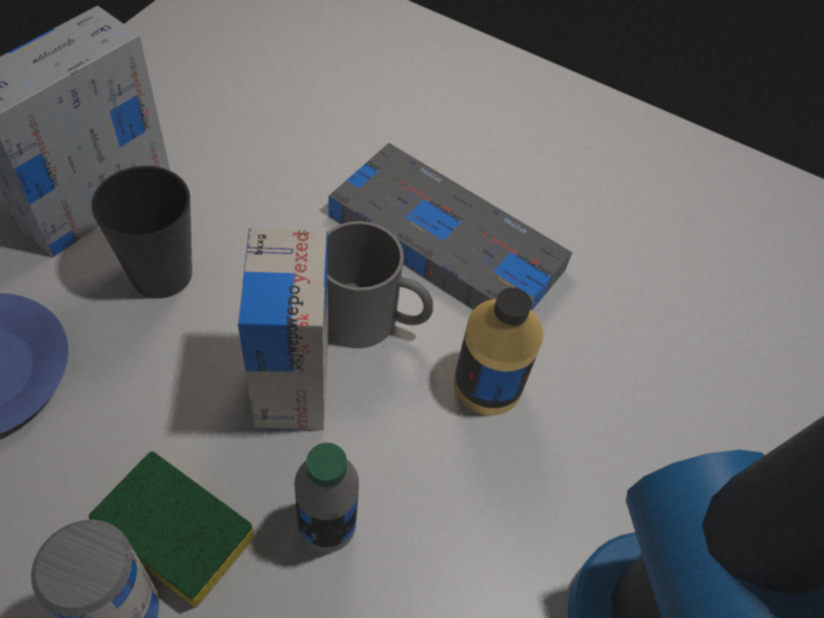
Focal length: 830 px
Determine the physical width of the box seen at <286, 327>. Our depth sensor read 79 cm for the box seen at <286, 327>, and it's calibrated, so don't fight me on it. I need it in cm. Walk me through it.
Depth ≈ 79.0 cm (your figure)
Opposite edges: (238, 328), (327, 328)
Span in the image = 327 - 238 = 89 px
Physical span = depth · span in the image / focal length = 79.0 · 89 / 830 = 8.5 cm
